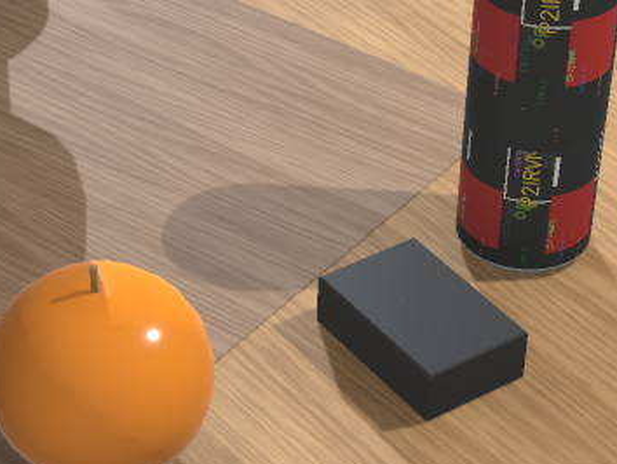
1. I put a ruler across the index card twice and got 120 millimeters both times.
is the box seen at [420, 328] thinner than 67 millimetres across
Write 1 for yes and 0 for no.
1
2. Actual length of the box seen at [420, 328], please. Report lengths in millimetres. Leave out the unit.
71
